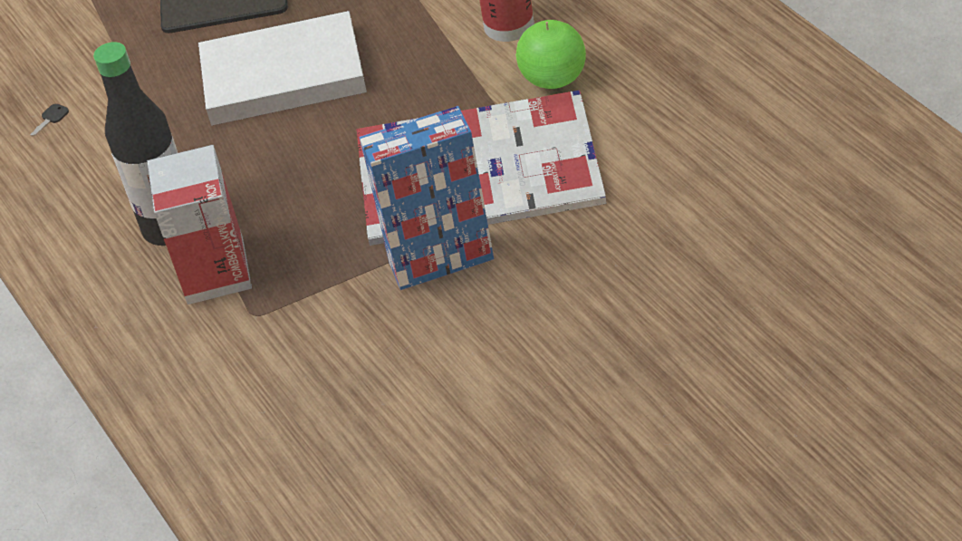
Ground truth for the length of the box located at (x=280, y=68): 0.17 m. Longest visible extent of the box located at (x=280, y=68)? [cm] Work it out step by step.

Physical span: about 17.0 cm (your figure)
So the length is 17.0 cm.
